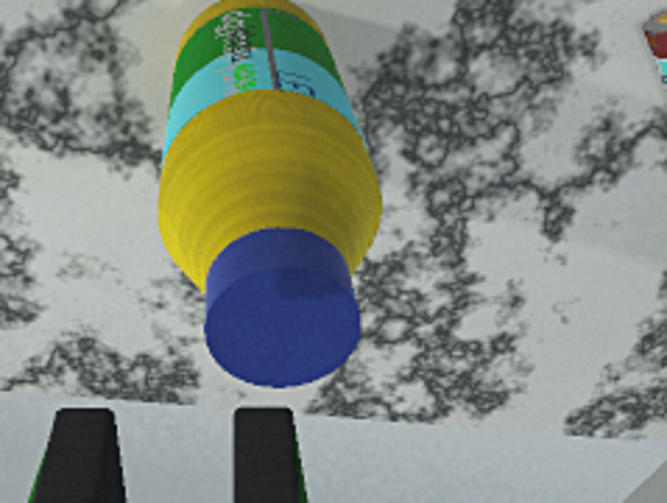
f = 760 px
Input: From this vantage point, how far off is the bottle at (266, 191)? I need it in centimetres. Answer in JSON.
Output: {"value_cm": 15.4}
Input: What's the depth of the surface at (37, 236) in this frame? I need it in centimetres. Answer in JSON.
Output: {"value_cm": 27.9}
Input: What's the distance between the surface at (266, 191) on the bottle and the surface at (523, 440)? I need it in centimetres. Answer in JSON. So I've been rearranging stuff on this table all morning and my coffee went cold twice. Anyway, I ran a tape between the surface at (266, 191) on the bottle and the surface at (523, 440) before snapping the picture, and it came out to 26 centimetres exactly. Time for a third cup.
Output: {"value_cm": 26}
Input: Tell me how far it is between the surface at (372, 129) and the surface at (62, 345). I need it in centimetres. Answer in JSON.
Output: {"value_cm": 15.4}
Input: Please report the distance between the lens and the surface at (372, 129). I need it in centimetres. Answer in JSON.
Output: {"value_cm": 26.7}
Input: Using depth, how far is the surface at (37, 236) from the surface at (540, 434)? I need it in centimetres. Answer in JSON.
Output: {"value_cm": 24.2}
